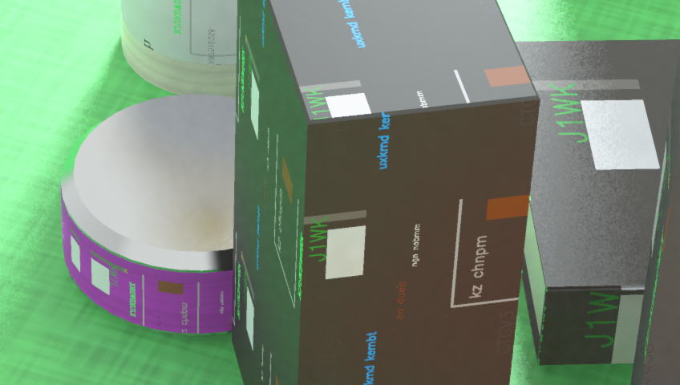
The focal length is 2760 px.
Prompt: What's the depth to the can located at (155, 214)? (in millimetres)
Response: 847

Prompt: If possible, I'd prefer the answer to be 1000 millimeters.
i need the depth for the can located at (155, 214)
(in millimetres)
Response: 847

